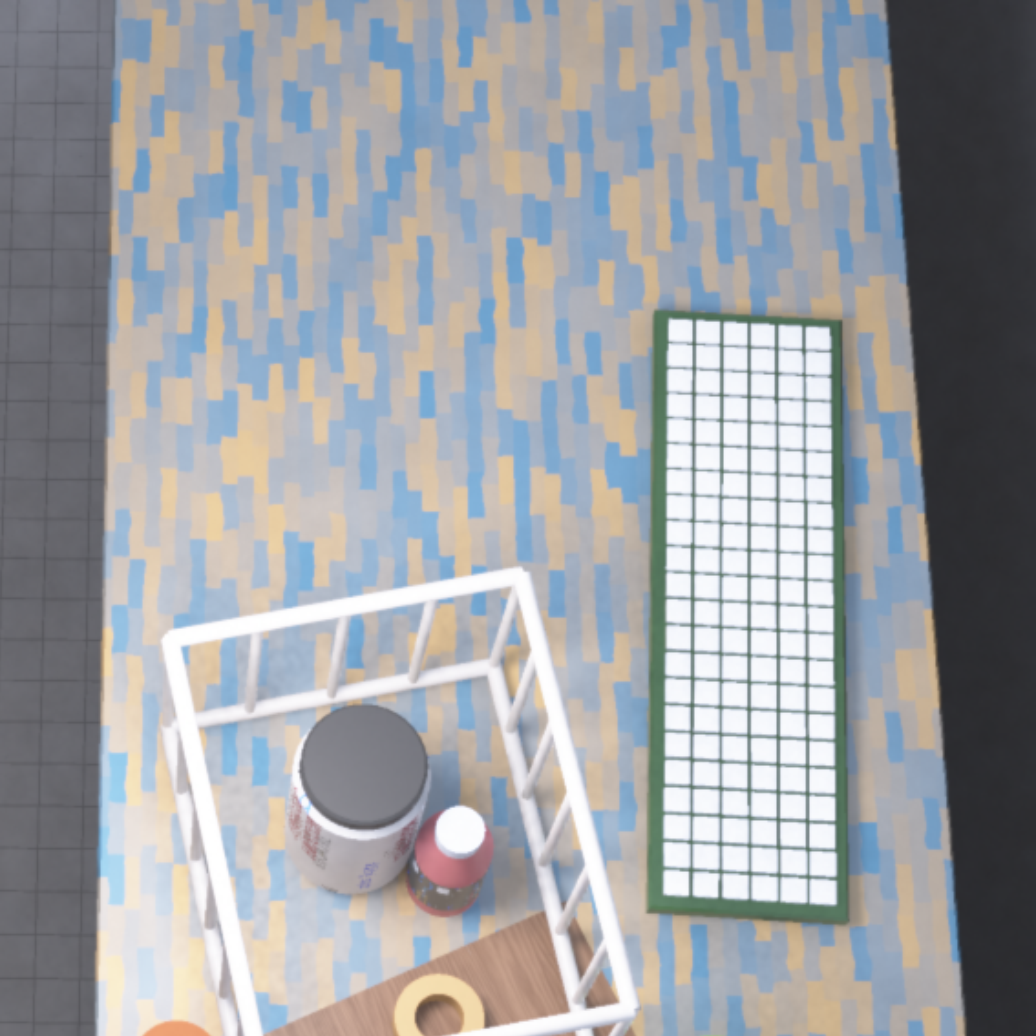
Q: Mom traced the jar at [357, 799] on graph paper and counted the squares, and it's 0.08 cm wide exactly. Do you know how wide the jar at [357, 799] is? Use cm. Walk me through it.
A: 0.08 cm can't be right, so I'll go by the picture.
Distance from the camera ≈ 188.1 cm
Endpoints: (291, 788), (423, 810)
Size in pixels = √((423 - 291)² + (810 - 788)²) = 134 px
Focal length ≈ 3070 px
Real size = distance from the camera · size in pixels / focal length = 188.1 · 134 / 3070 = 8.2 cm
